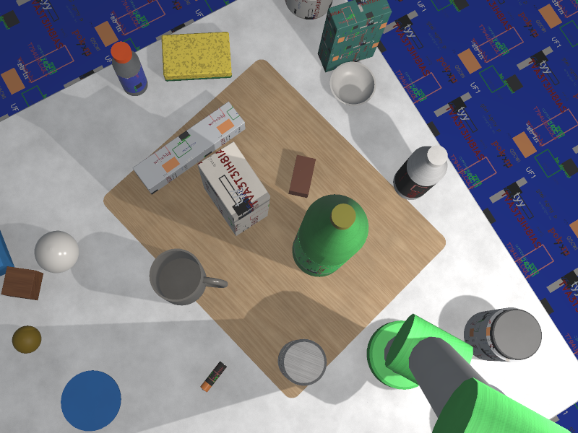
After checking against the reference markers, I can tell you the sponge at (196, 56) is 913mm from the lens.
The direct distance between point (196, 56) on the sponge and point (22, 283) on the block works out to 357mm.
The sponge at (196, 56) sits 913mm from the camera.
